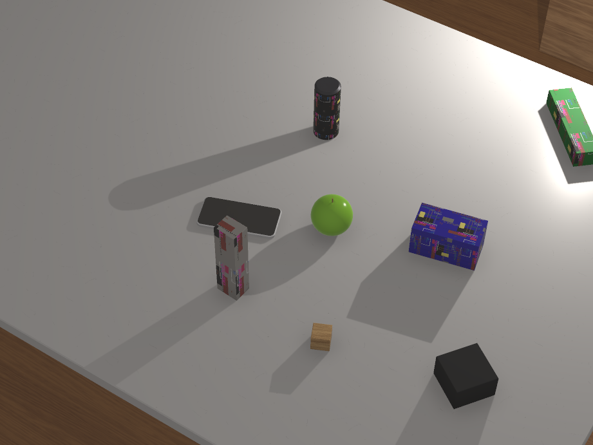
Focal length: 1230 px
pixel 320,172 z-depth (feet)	8.1
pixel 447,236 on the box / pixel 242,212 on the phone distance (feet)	1.3
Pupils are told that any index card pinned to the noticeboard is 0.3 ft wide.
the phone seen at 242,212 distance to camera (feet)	7.8
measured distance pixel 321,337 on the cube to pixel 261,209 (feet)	1.1
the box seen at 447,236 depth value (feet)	7.5
